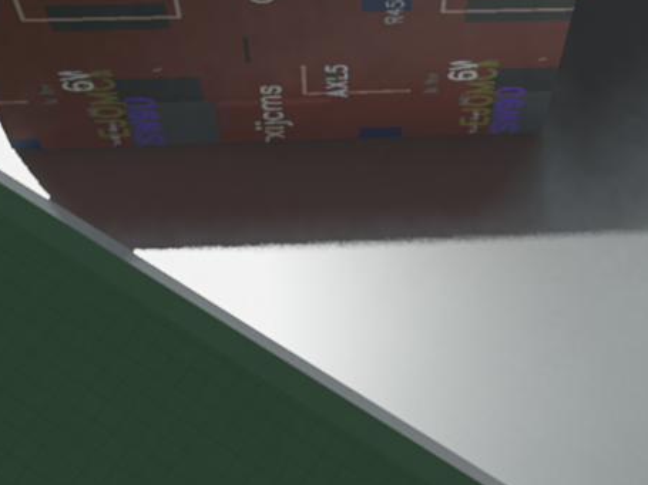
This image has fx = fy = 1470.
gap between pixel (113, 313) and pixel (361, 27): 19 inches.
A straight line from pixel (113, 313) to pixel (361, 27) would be 19 inches long.
